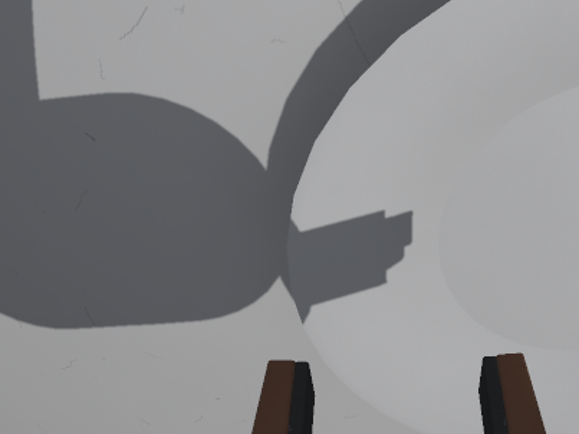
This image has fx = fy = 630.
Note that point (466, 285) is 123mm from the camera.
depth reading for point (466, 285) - 123mm.
